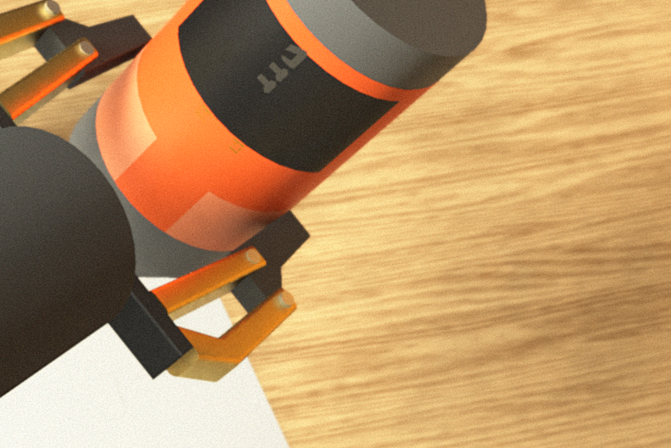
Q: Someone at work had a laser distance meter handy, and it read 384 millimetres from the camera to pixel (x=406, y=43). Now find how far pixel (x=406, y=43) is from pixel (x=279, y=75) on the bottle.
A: Going straight from pixel (x=279, y=75) on the bottle to pixel (x=406, y=43) covers 35 millimetres.
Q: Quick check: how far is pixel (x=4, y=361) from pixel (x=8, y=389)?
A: From pixel (x=4, y=361) to pixel (x=8, y=389) it is 13 millimetres.
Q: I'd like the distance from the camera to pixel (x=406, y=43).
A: Pixel (x=406, y=43) has a depth from the camera of 384 millimetres.
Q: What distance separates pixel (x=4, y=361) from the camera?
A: In camera coordinates, pixel (x=4, y=361) has a depth of 338 millimetres.
